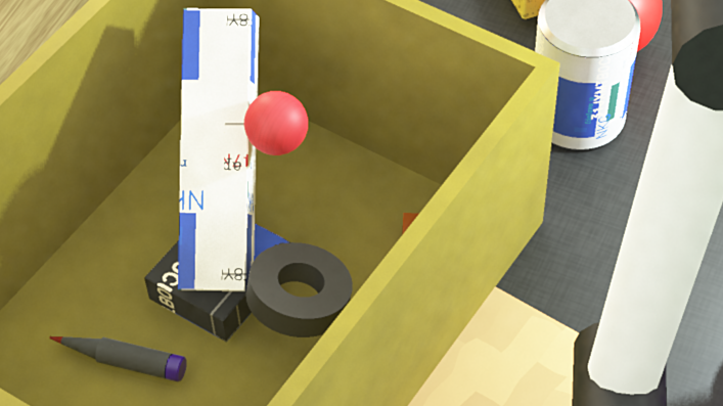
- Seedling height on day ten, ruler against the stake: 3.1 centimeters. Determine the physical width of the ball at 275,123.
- 4.1 centimeters, roughly.
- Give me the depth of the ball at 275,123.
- It's roughly 103.4 centimeters from the lens.
